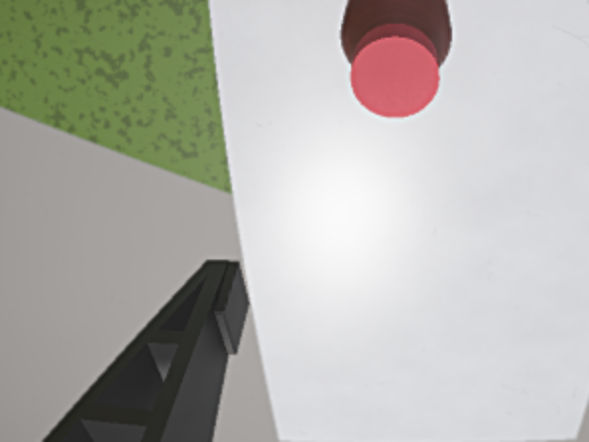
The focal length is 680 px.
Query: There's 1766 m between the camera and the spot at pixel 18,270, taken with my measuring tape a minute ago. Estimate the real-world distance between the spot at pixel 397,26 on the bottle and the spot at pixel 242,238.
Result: ~241 mm
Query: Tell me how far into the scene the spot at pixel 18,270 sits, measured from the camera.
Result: That 1766 m doesn't fit this picture. I'd estimate 1766 mm.
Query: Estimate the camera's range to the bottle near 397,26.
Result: ~220 mm
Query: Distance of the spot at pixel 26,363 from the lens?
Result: ~2010 mm
